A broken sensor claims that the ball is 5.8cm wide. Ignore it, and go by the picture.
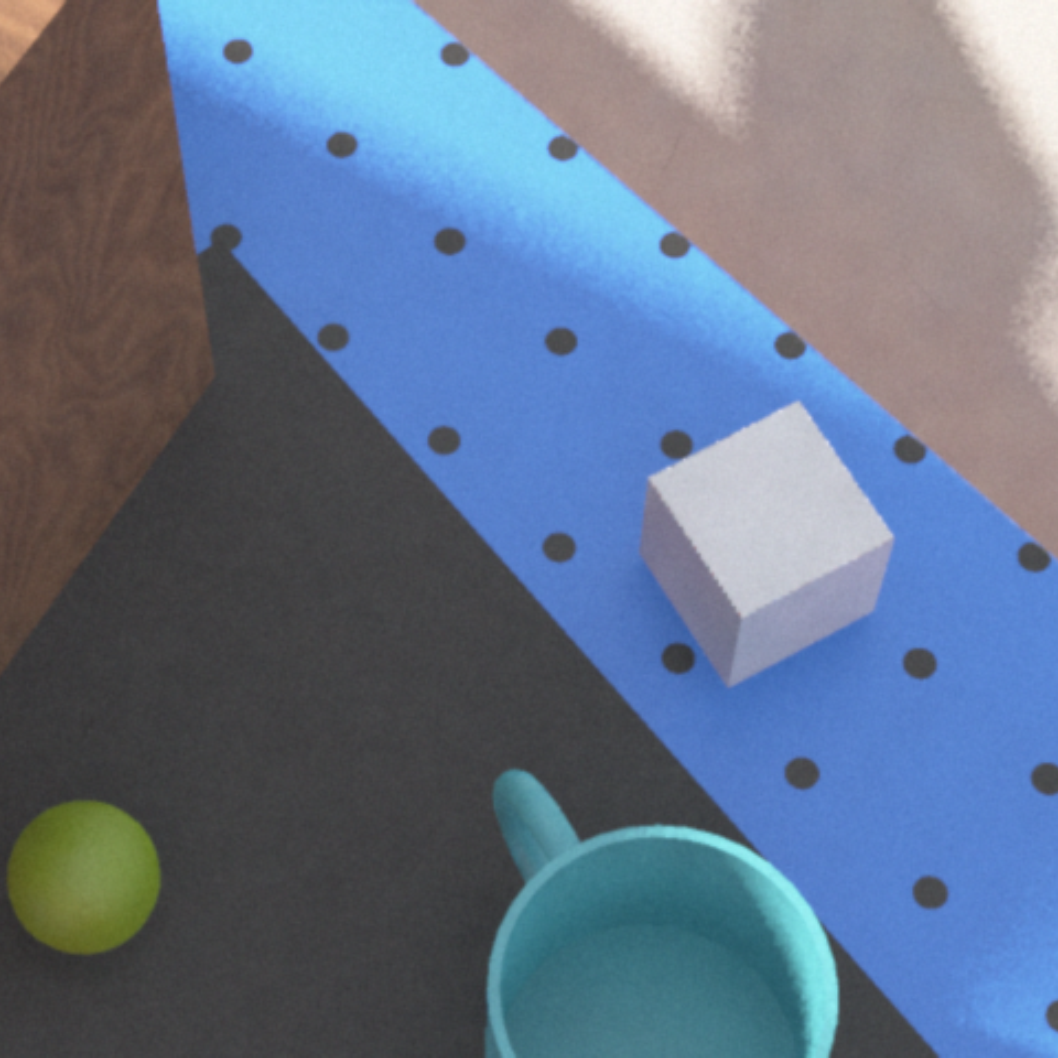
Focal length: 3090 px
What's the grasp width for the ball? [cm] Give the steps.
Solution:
Distance ≈ 85.8 cm
Edges: (29, 931), (138, 822)
Apparent size = √((138 - 29)² + (931 - 822)²) = 154 px
Actual size = distance · apparent size / focal length = 85.8 · 154 / 3090 = 4.3 cm
